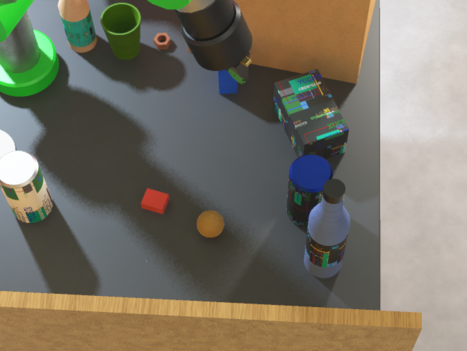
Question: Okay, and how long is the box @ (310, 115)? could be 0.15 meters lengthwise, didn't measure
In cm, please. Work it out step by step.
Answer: Depth ≈ 154.8 cm
Endpoints: (291, 77), (329, 156)
Size in pixels = √((329 - 291)² + (156 - 77)²) = 88 px
Focal length ≈ 940 px
Real size = depth · size in pixels / focal length = 154.8 · 88 / 940 = 14.5 cm
